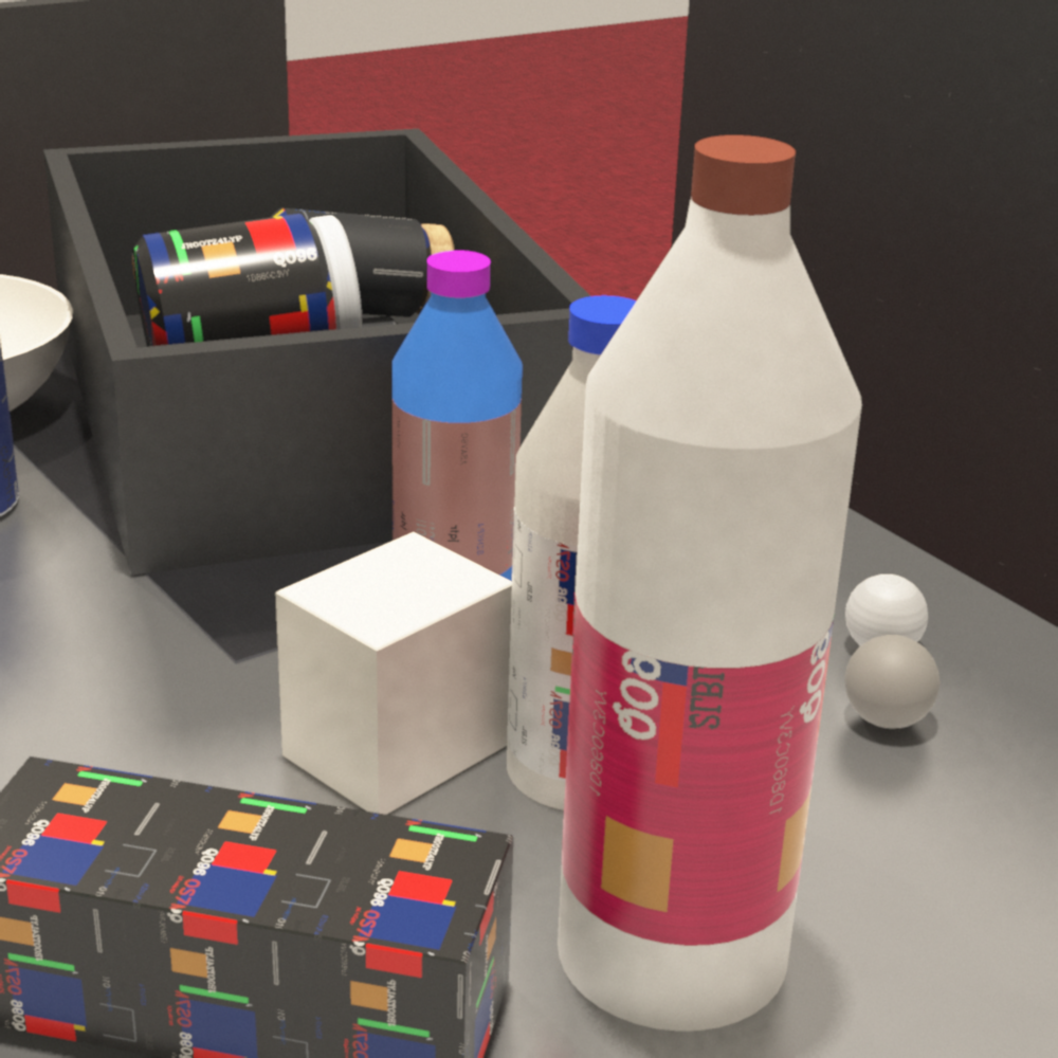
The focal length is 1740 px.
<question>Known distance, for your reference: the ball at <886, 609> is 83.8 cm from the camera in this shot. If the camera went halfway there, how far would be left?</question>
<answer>41.9 cm</answer>
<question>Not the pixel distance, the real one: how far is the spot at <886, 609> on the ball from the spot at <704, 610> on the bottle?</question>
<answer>31.4 cm</answer>
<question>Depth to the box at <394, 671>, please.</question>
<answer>70.5 cm</answer>
